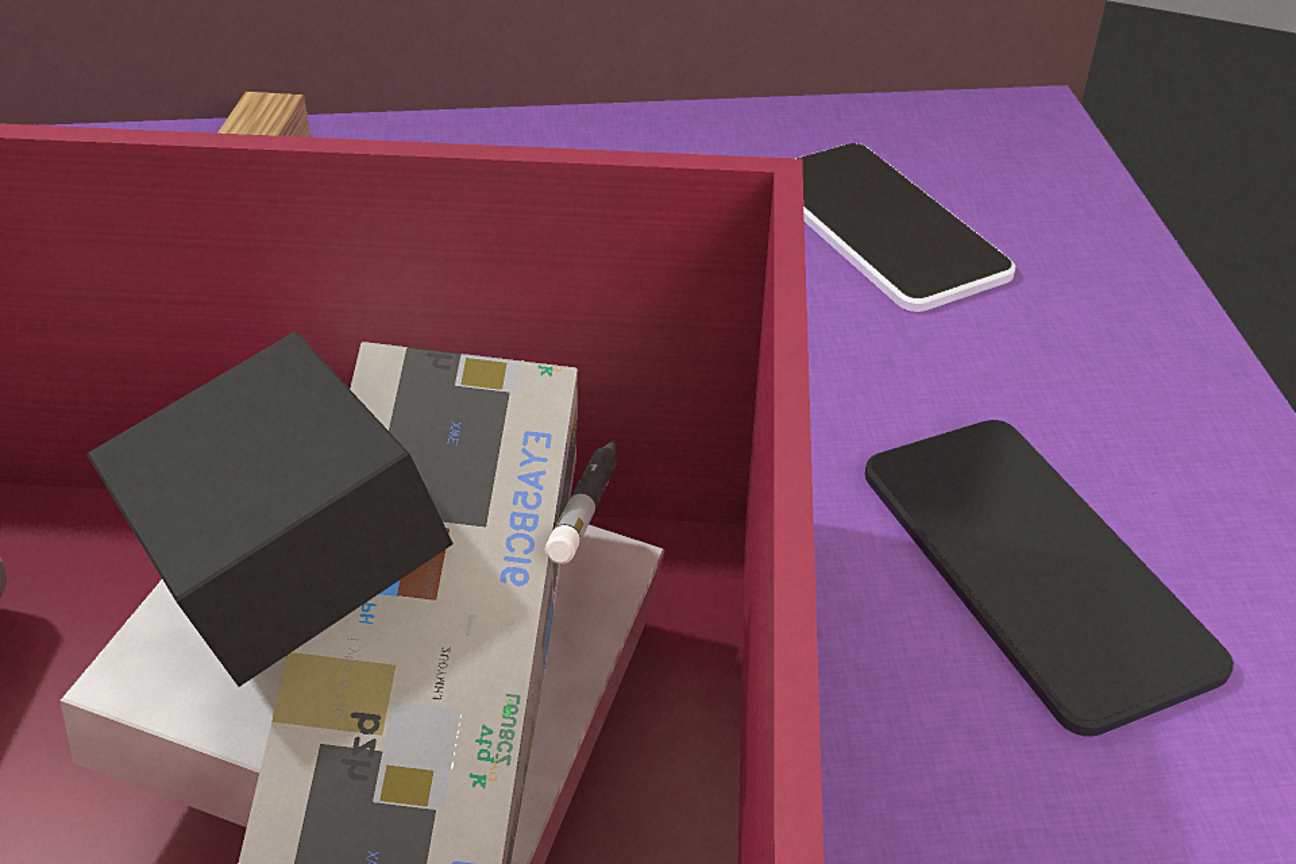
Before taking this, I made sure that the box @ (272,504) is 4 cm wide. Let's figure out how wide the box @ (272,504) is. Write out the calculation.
Real size = 4.0 cm (given)
No estimate is needed, so the answer is 4.0 cm.
